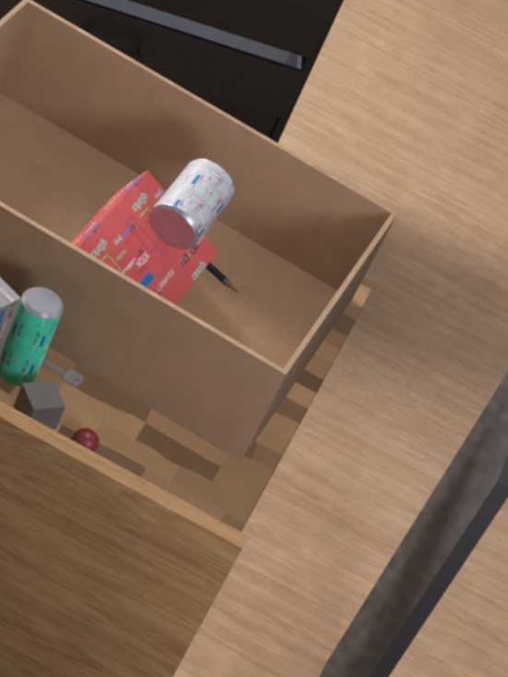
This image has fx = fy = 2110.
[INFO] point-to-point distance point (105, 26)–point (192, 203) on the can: 1.3 metres
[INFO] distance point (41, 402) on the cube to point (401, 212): 2 metres
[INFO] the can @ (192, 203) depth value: 2.8 metres
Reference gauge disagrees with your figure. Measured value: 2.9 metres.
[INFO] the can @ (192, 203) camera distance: 2.9 metres
